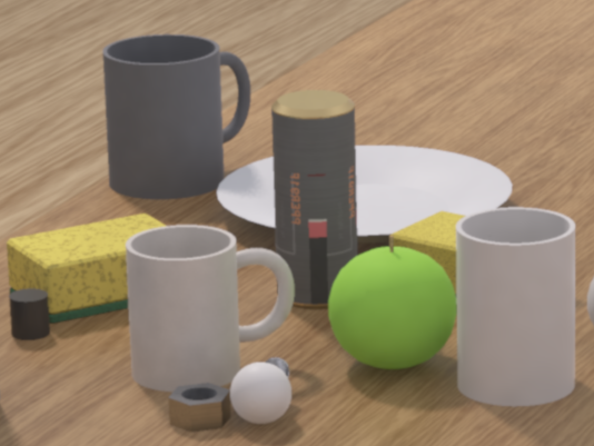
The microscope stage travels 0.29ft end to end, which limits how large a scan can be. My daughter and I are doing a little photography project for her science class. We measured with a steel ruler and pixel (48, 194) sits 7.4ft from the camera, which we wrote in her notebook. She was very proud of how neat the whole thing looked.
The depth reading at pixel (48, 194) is 7.4ft.
